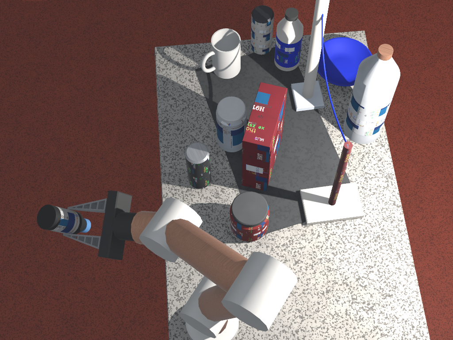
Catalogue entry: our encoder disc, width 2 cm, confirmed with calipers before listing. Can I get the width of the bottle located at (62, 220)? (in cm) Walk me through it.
Depth ≈ 145.5 cm
Edge pixels: (61, 232), (67, 208)
Size in the image = √((67 − 61)² + (232 − 208)²) = 25 px
Focal length ≈ 720 px
Real size = depth × size in the image / focal length = 145.5 × 25 / 720 = 5.1 cm
